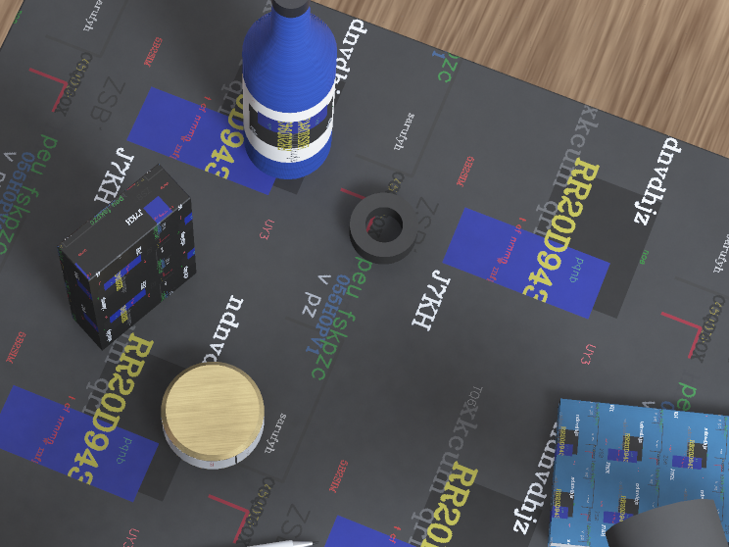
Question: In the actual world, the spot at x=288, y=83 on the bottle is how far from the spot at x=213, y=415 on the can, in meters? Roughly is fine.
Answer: About 0.3 meters.

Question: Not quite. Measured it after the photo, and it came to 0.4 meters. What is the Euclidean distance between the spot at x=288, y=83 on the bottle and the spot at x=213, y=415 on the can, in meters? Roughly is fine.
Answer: 0.4 meters, going by the figure you gave.

